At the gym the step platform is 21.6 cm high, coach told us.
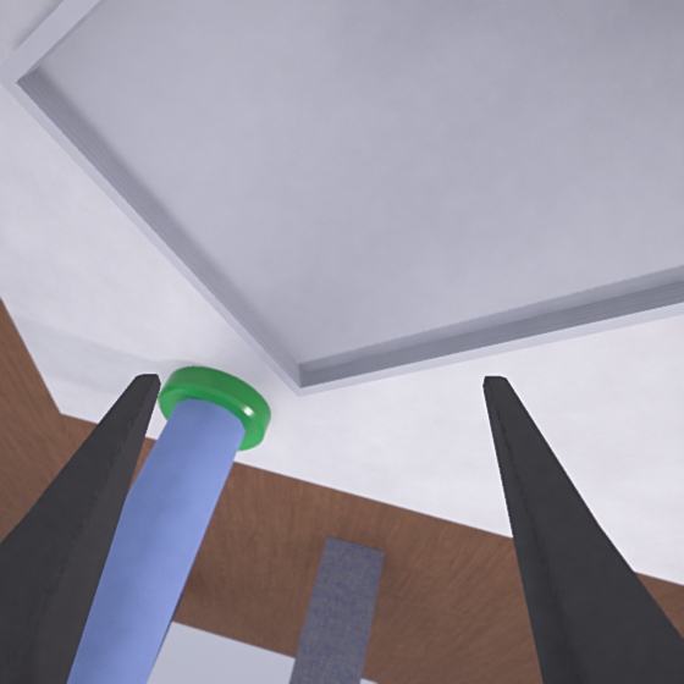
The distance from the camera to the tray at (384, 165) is 24.9 cm.
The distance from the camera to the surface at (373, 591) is 204.7 cm.
